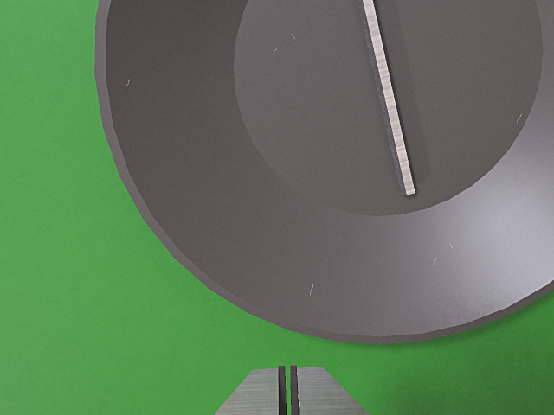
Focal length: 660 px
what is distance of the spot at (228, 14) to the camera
It's about 19.8 centimetres away.
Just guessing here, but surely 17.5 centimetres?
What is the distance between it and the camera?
19.8 centimetres.
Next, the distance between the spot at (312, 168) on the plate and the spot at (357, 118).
I get 2.2 centimetres.
